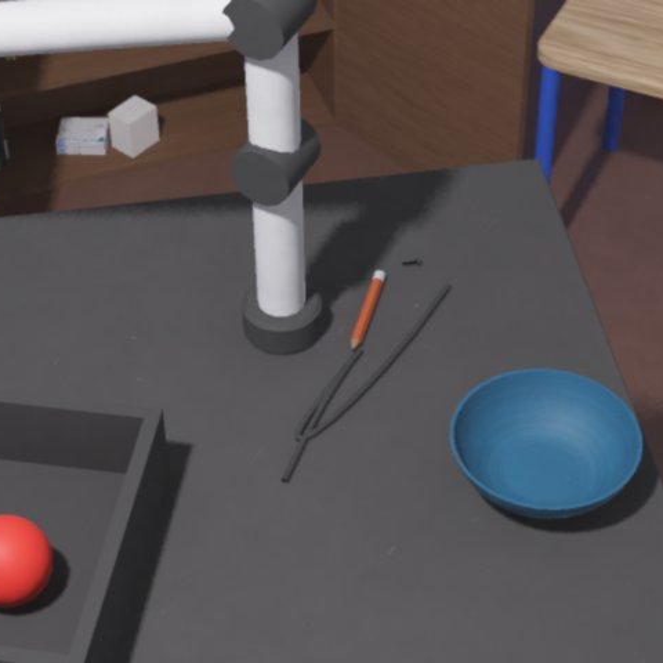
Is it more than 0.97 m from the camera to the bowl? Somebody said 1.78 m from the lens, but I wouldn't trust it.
Yep.
